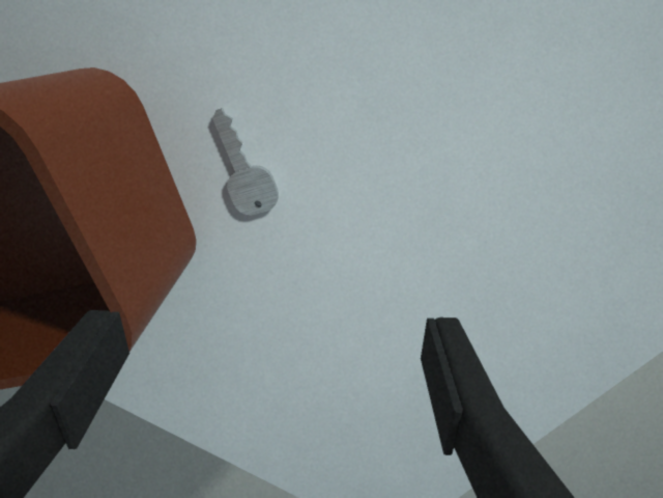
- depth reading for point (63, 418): 7.2 cm.
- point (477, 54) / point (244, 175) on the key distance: 12 cm.
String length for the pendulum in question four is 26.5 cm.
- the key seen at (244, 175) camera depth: 22.5 cm.
